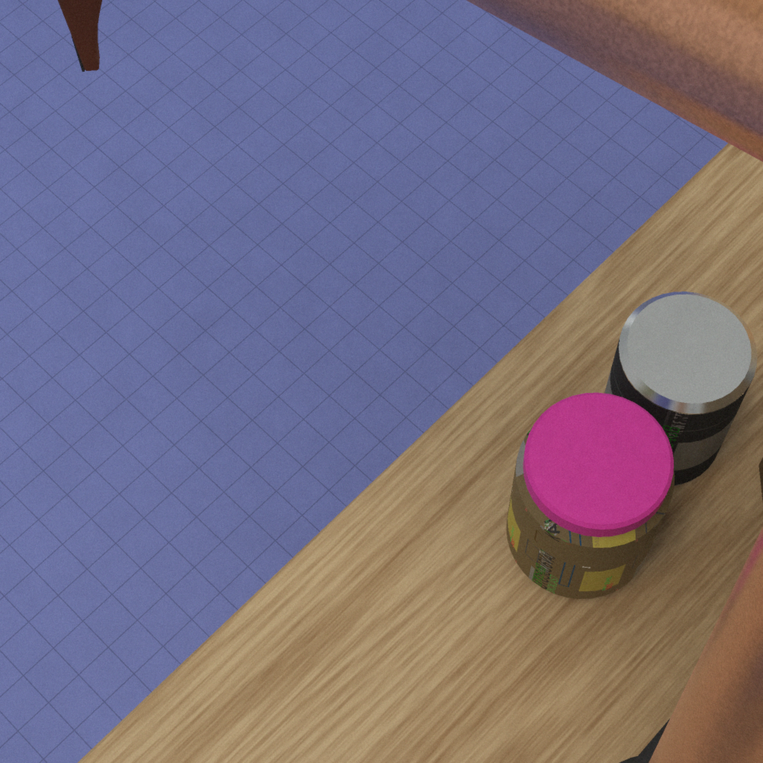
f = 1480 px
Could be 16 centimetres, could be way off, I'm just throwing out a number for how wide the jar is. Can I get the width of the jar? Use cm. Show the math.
Distance from the camera: about 77.4 cm
Endpoints: (516, 464), (659, 526)
Size in pixels = sqrt((659 - 516)^2 + (526 - 464)^2) = 156 px
Real size = distance from the camera * size in pixels / focal length = 77.4 * 156 / 1480 = 8.2 cm
